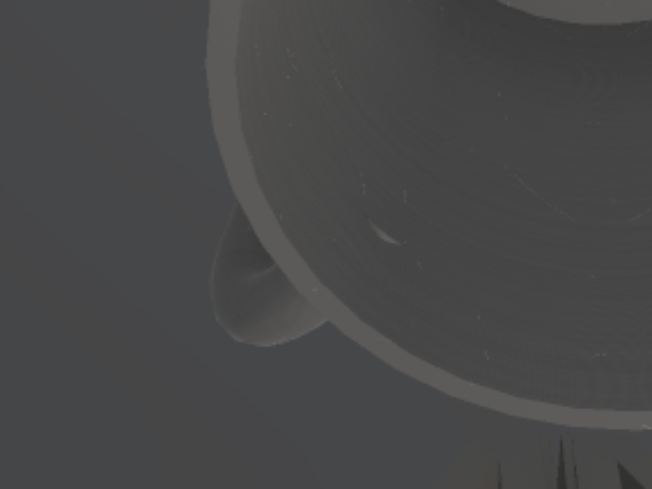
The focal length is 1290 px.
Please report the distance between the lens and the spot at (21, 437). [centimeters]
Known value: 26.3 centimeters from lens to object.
26.3 centimeters
